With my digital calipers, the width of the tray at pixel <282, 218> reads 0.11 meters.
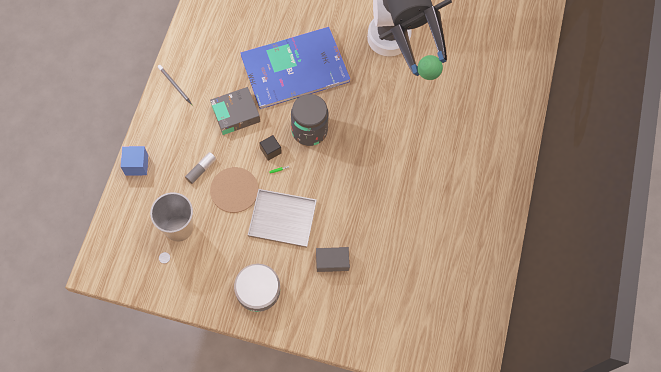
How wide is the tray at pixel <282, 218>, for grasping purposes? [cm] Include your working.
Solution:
Physical span = 11.0 cm (from the question)
So the width is 11.0 cm.
